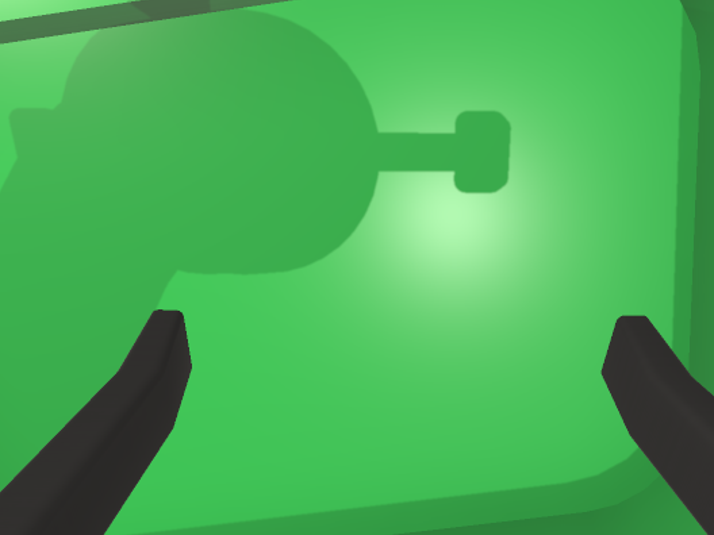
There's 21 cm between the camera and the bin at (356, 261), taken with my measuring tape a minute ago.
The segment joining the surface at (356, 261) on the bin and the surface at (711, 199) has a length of 11 cm.
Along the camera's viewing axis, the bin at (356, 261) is 21 cm out.
